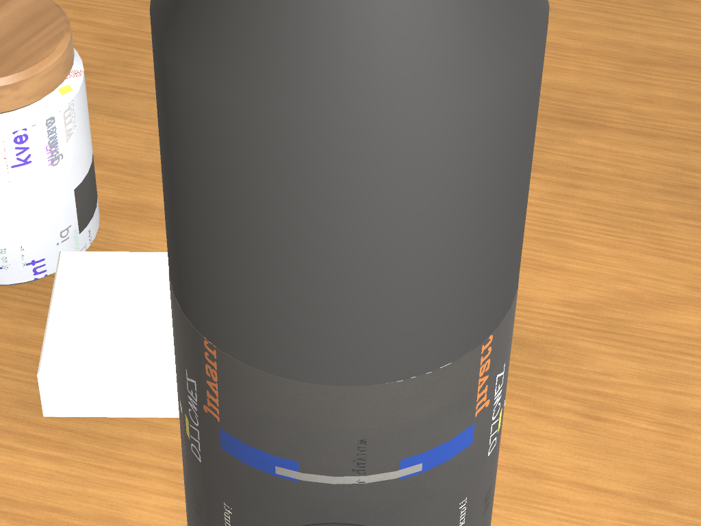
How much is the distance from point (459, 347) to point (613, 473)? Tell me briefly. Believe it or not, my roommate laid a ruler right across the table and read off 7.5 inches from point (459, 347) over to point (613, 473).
As the crow flies, point (459, 347) to point (613, 473) is 7.5 inches.
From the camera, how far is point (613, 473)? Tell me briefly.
Seen from the camera, point (613, 473) lies at a depth of 21.7 inches.
